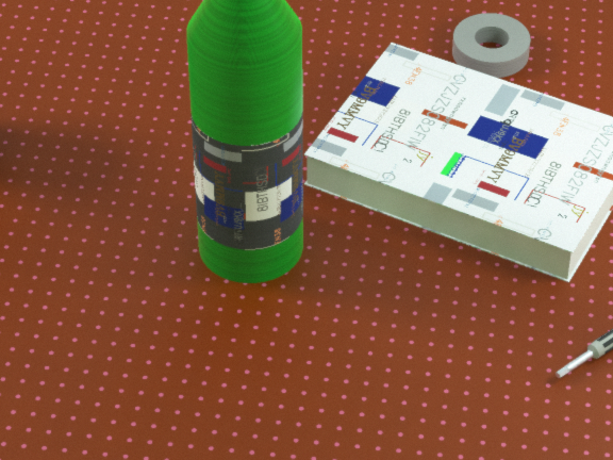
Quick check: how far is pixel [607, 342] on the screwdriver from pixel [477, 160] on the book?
Around 0.21 m.
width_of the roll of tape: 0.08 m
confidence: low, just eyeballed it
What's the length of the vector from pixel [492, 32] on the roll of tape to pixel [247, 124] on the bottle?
Around 0.41 m.
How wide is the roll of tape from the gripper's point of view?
Around 0.07 m.
